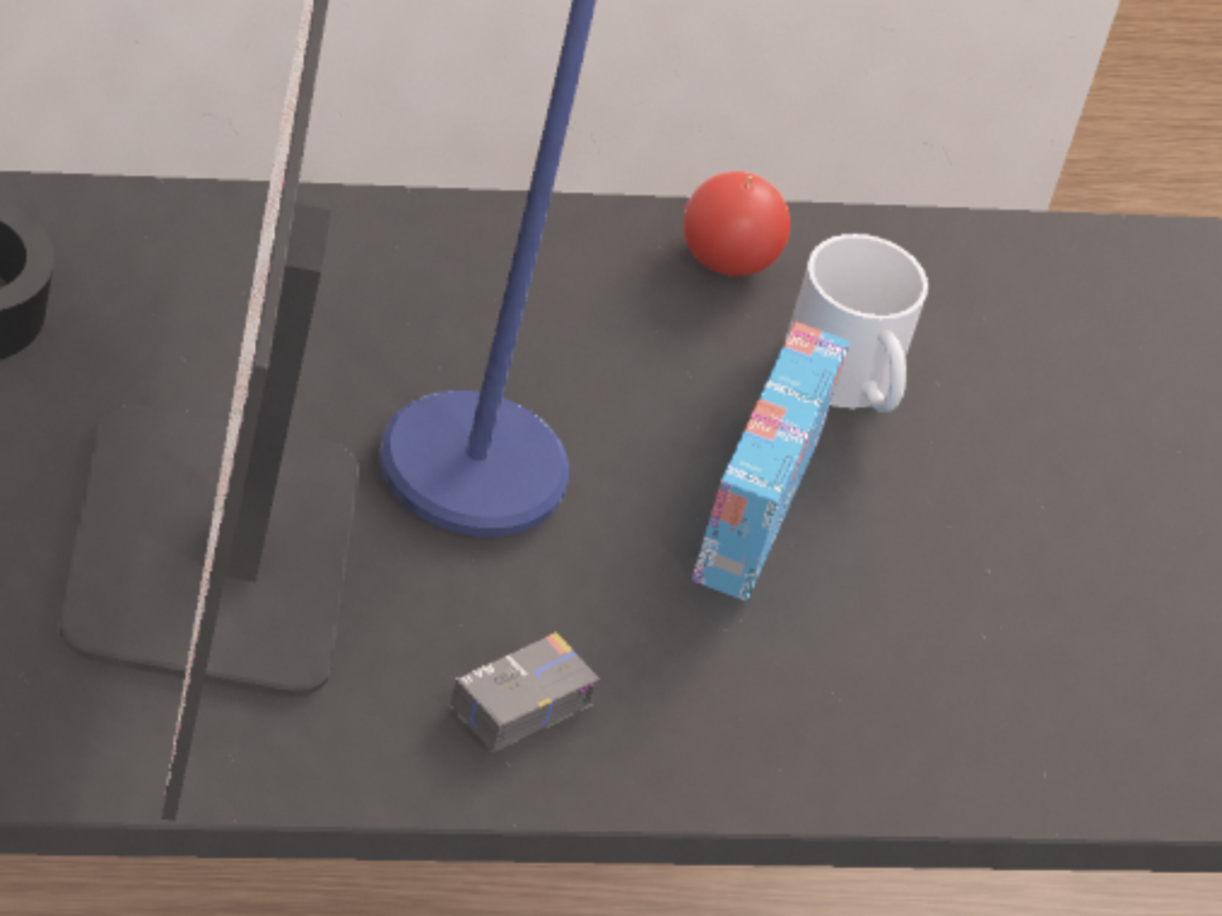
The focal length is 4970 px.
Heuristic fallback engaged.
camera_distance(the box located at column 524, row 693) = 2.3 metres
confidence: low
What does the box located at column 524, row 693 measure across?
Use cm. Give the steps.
Distance ≈ 305.3 cm
Edges: (507, 657), (541, 726)
Size in the image = √((541 - 507)² + (726 - 657)²) = 77 px
True size = distance · size in the image / focal length = 305.3 · 77 / 4970 = 4.7 cm
